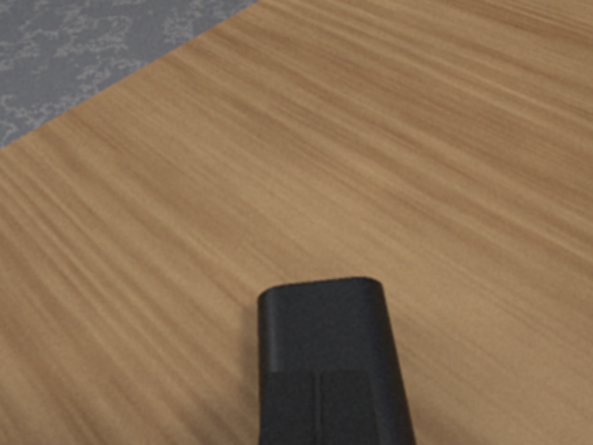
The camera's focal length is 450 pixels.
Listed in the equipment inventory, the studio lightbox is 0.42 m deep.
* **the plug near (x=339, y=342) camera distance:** 0.12 m
